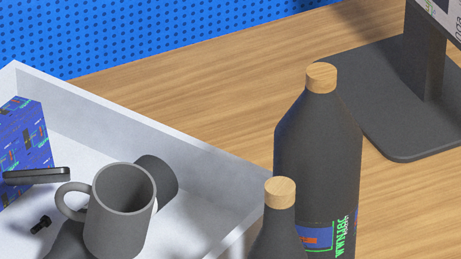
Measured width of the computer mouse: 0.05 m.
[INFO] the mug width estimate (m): 0.1
